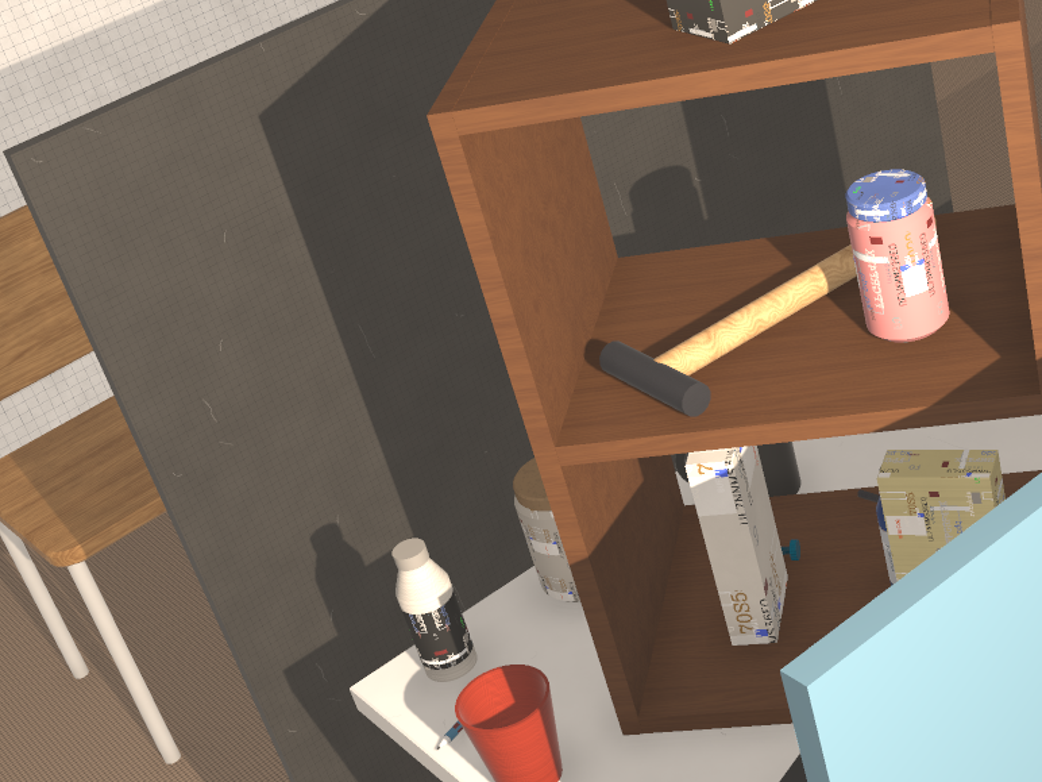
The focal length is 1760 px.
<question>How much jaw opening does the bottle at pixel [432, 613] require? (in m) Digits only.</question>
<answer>0.05</answer>
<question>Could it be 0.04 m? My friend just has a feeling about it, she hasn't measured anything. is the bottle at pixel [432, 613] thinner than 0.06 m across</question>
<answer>yes</answer>
